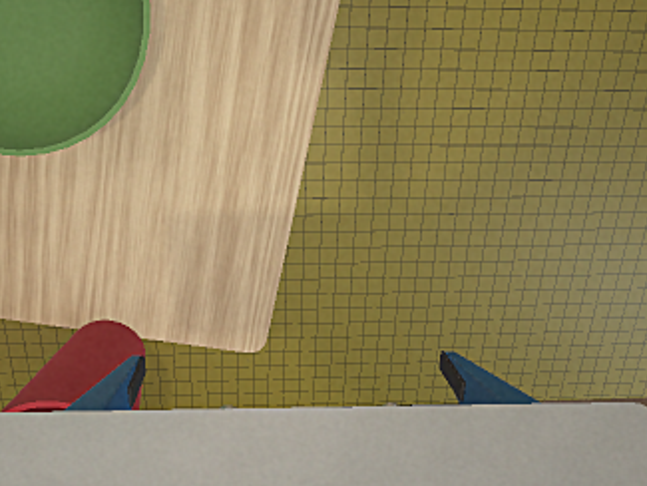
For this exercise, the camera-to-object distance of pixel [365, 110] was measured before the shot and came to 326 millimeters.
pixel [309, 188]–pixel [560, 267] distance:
197 millimeters
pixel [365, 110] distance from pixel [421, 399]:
229 millimeters
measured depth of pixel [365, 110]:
326 millimeters
